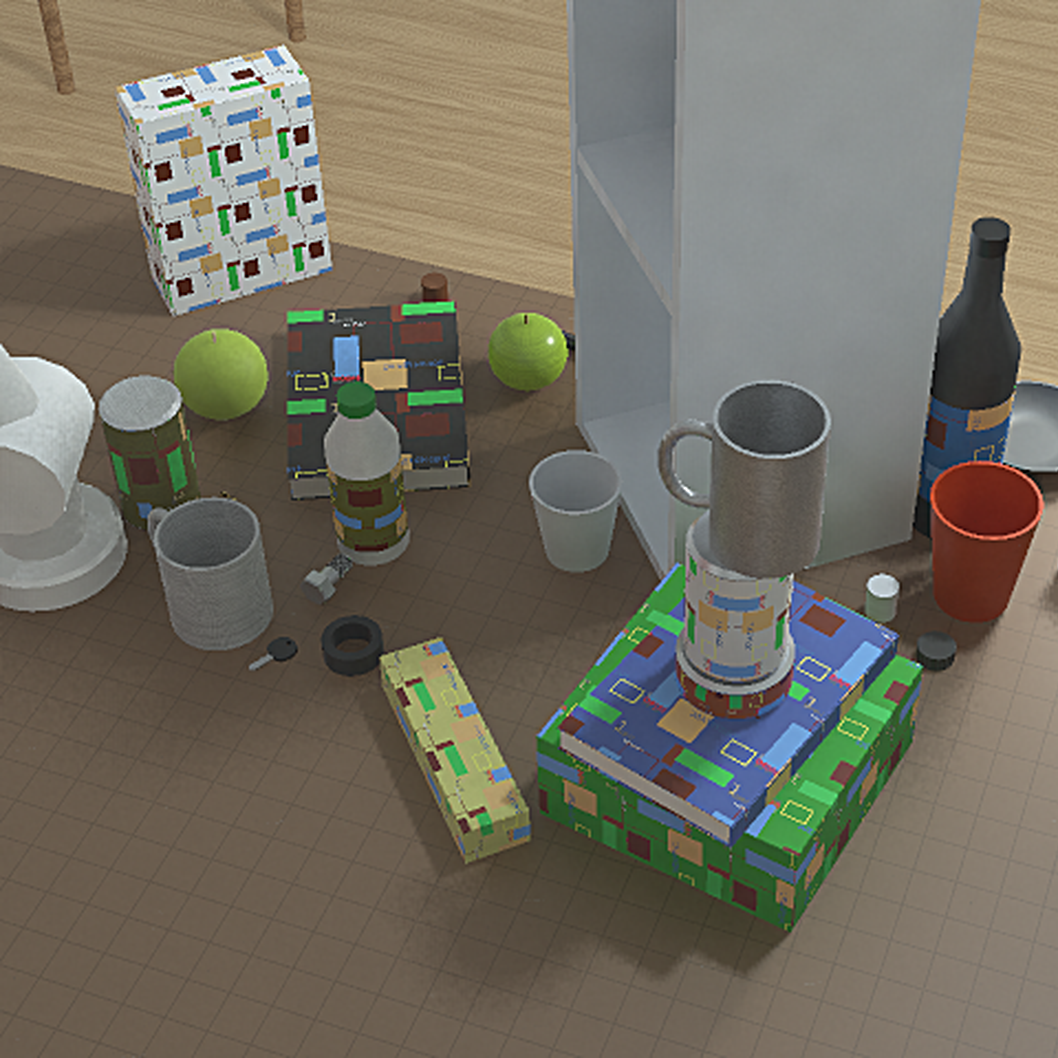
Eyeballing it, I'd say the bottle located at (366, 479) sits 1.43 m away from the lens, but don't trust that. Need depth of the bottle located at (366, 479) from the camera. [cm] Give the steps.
Actual size ≈ 5.8 cm
Edge pixels: (328, 477), (400, 468)
Apparent size = √((400 - 328)² + (477 - 468)²) = 73 px
Focal length ≈ 2140 px
Depth = focal length × actual size / apparent size = 2140 × 5.8 / 73 = 170.0 cm
